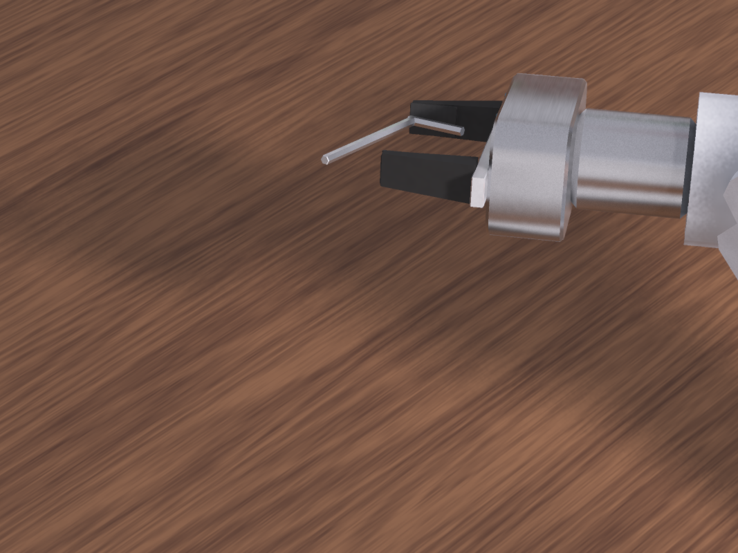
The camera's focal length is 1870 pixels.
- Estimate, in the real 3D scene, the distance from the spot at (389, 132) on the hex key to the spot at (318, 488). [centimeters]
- 22.2 cm
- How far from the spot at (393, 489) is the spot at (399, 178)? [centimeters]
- 23.5 cm
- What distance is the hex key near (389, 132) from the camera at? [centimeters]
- 87.8 cm
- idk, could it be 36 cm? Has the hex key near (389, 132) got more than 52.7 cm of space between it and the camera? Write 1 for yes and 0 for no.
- 1
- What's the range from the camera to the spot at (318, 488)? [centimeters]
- 100.2 cm
